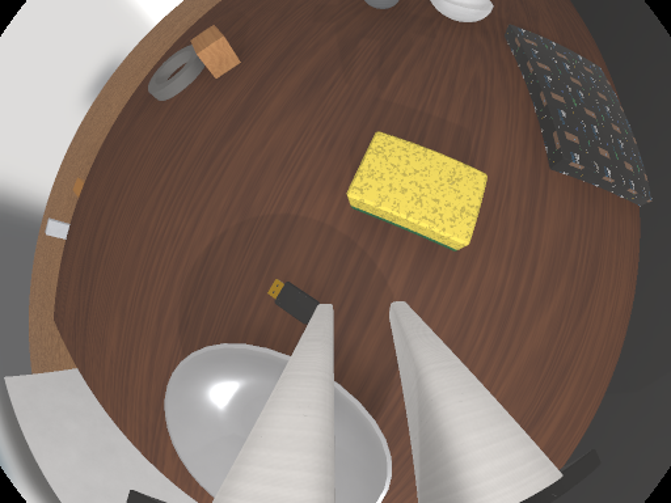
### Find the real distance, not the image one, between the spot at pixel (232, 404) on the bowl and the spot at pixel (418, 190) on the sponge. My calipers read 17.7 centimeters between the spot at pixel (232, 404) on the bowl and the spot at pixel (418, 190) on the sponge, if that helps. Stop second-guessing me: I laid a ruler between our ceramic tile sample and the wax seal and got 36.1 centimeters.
17.7 centimeters.

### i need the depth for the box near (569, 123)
11 centimeters.

